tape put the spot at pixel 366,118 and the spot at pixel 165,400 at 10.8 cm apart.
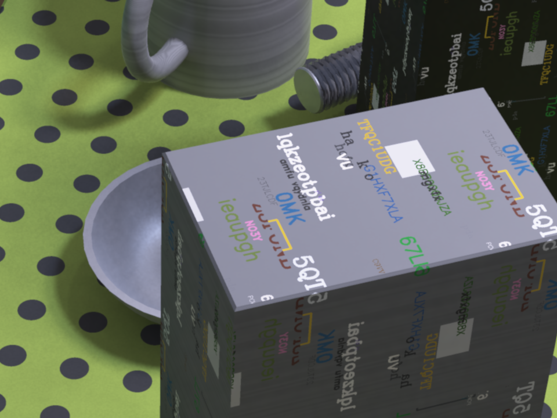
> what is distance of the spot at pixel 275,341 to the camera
approx. 52.7 cm
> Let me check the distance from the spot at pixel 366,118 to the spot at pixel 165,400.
10.8 cm
